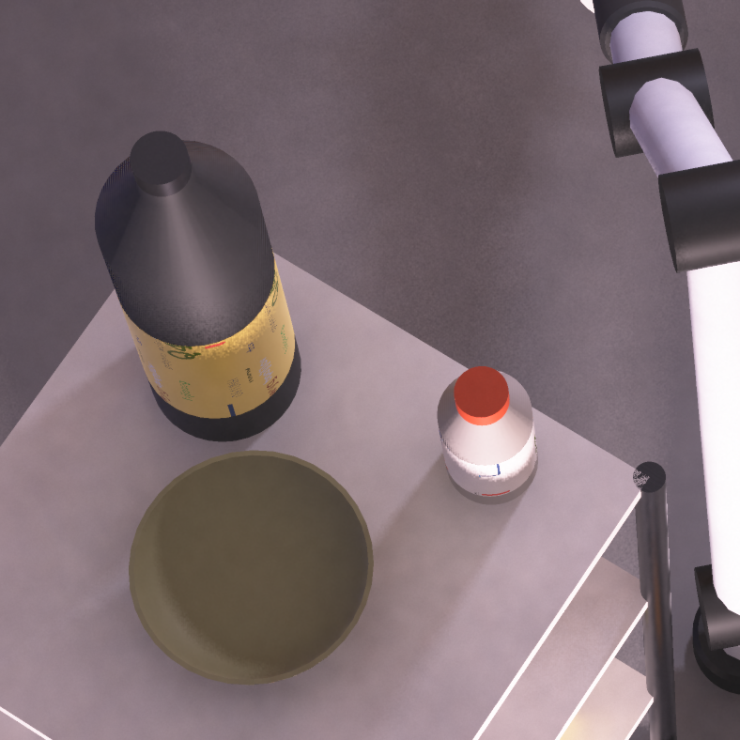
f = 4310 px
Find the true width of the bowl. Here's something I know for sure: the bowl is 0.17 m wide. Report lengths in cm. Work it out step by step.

Real span ≈ 17.0 cm (your figure)
Answer: 17.0 cm
